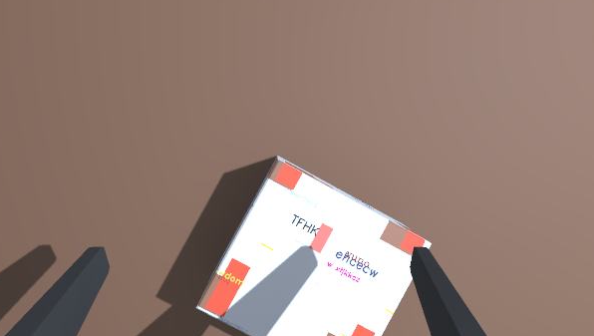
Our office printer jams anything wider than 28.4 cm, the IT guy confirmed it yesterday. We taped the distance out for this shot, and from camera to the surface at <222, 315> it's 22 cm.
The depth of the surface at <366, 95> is 27.1 cm.
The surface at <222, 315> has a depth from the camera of 22 cm.
